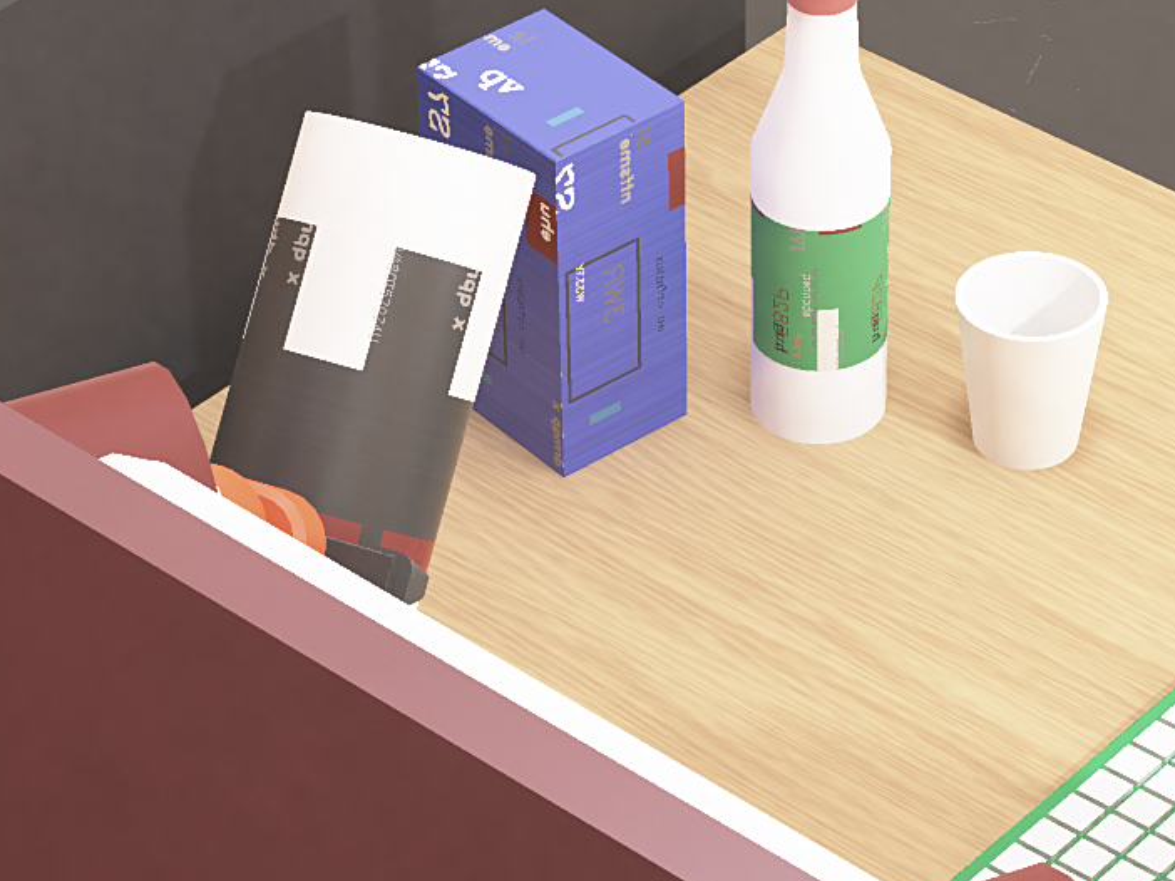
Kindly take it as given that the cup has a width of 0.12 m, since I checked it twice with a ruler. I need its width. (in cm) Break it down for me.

True size = 12.0 cm (your figure)
There's nothing to calculate: the width is 12.0 cm.
